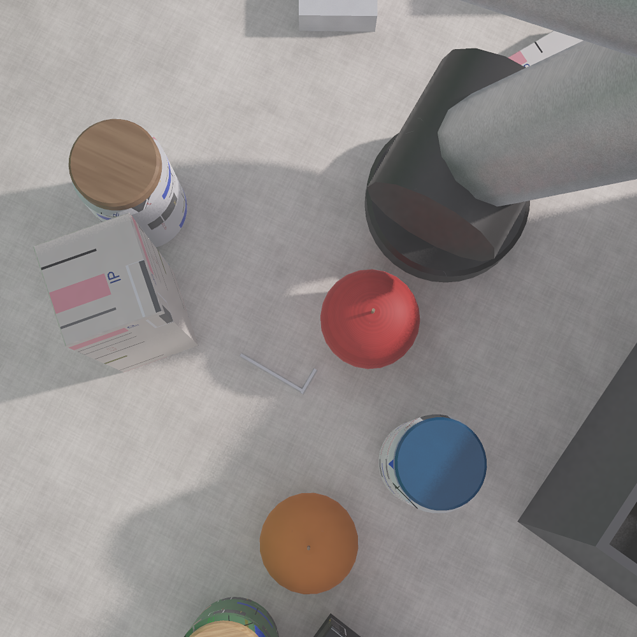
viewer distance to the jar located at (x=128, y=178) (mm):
683
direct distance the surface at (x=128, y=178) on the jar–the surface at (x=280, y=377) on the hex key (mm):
218
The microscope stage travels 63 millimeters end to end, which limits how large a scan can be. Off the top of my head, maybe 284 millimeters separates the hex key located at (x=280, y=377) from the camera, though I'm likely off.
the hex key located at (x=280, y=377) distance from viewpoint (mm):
793
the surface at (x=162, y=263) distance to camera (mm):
739
